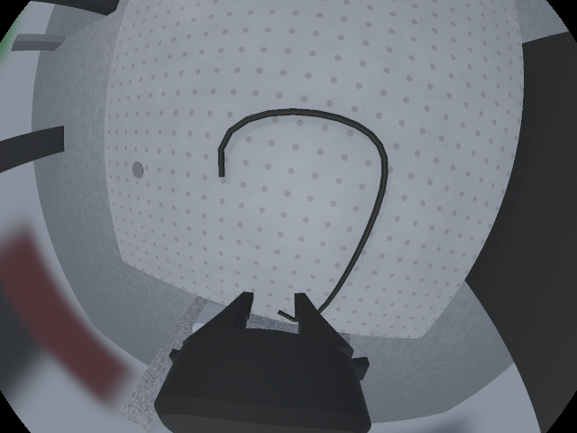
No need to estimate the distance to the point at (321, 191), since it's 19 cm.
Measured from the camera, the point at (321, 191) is 19 cm away.
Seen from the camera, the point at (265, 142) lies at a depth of 18.1 cm.
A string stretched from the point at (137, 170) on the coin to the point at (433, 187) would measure 33.5 cm.
